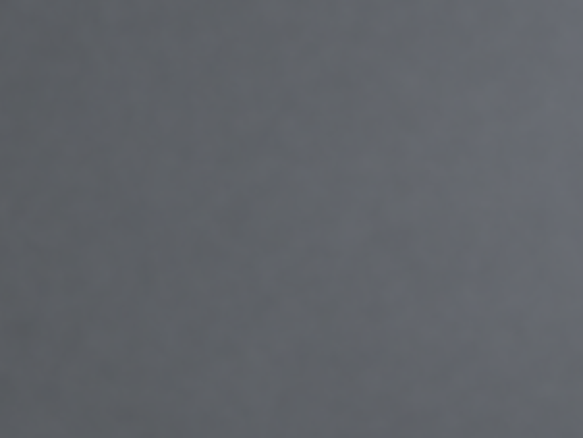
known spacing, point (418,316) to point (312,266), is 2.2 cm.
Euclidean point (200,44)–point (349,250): 4.8 cm.
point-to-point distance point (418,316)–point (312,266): 2.2 cm.
